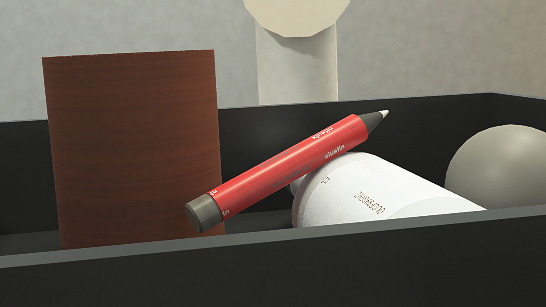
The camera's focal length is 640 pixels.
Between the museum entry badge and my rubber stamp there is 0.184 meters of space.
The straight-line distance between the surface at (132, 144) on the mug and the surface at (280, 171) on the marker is 0.066 meters.
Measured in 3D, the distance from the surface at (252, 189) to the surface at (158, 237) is 0.049 meters.
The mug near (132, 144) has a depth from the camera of 0.282 meters.
